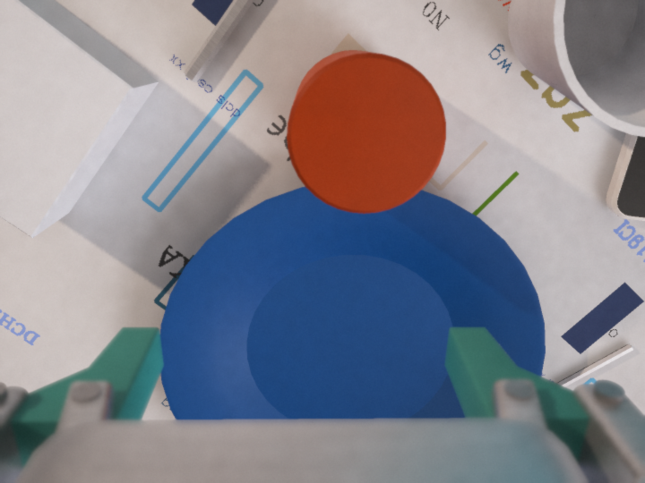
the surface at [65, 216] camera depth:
26.4cm
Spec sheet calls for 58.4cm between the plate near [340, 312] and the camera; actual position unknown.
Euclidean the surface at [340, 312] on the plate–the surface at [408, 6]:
15cm
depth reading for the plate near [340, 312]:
28.1cm
